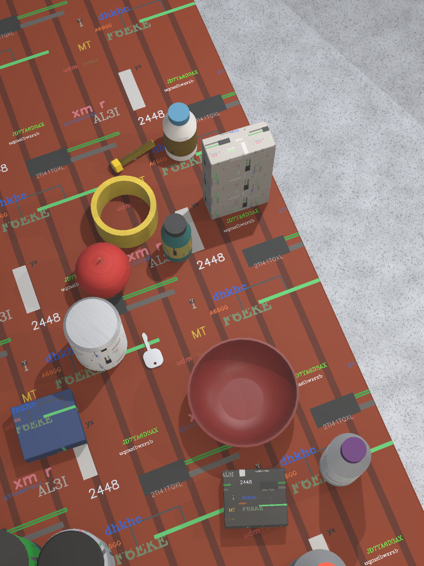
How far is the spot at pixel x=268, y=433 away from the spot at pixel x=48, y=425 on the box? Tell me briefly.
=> Roughly 1 ft.
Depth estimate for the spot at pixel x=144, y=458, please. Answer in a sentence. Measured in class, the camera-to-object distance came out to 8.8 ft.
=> No need to estimate: it's 8.8 ft.
